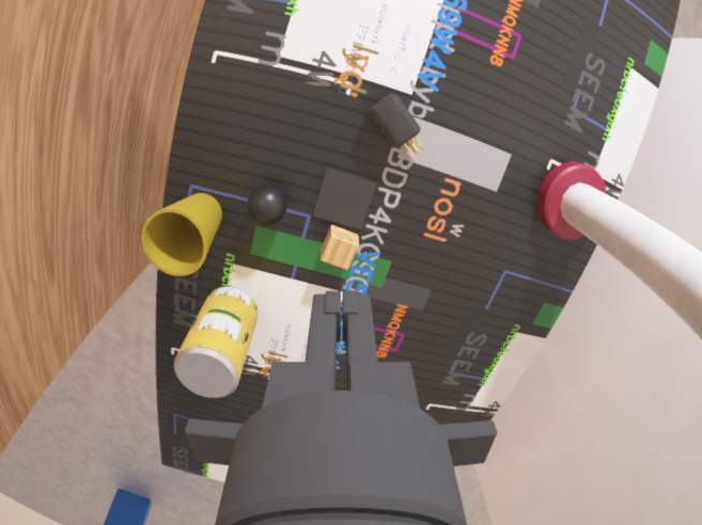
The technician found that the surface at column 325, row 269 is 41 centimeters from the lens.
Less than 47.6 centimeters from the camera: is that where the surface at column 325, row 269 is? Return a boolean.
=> True
